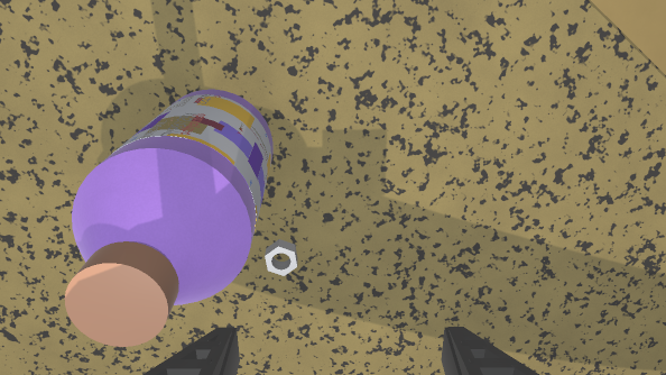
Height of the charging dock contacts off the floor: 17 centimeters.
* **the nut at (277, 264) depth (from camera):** 32 centimeters
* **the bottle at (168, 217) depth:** 17 centimeters
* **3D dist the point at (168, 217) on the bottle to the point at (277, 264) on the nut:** 16 centimeters
